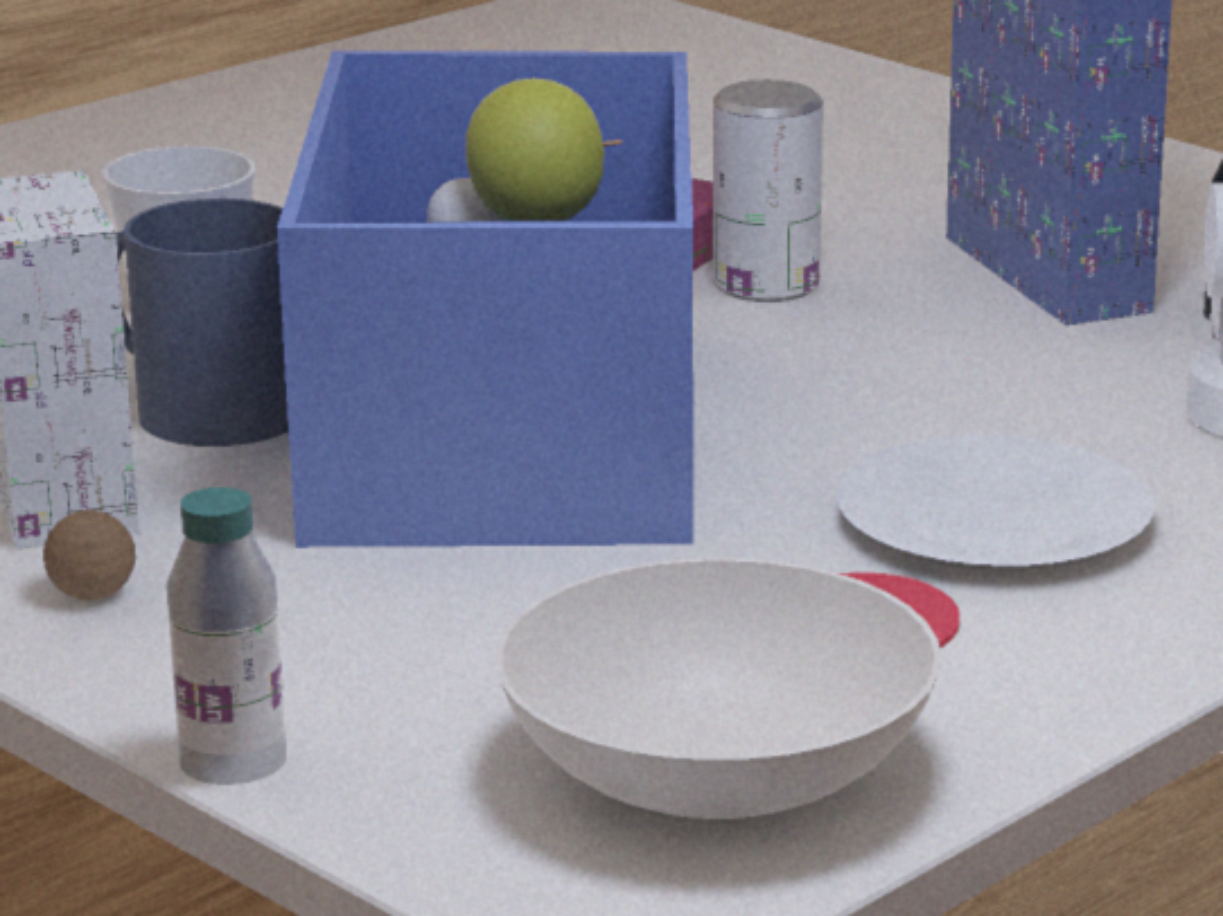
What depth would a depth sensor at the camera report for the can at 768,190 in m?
1.96 m.
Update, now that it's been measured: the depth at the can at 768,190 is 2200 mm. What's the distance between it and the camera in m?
2.2 m.
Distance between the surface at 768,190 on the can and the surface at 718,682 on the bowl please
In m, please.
0.59 m.
